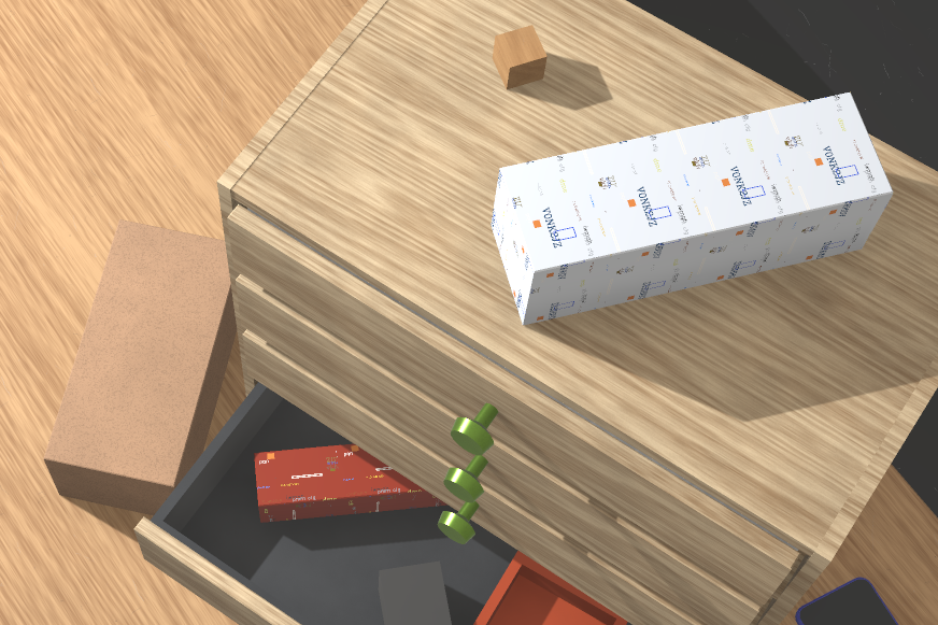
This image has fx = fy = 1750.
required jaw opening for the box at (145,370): 0.12 metres
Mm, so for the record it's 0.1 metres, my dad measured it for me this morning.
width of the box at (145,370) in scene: 0.1 metres
